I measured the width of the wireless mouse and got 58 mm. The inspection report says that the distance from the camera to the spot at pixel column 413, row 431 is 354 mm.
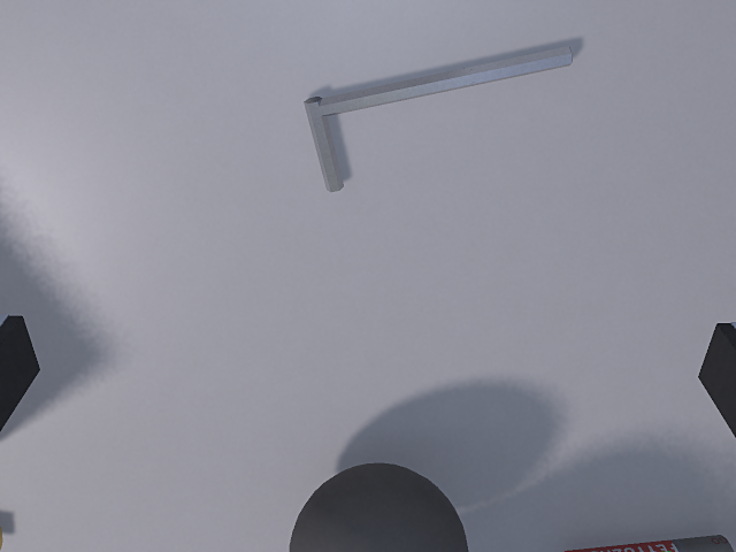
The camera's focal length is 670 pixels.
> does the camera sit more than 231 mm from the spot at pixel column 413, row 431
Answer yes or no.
Yes.
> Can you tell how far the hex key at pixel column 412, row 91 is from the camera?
248 mm.
